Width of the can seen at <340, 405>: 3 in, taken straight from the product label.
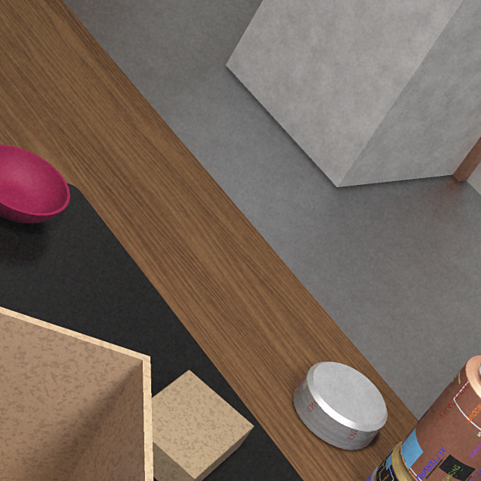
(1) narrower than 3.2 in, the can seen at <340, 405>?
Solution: yes
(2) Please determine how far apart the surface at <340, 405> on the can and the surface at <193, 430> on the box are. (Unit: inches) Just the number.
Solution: 6.3
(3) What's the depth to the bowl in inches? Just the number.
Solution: 48.5
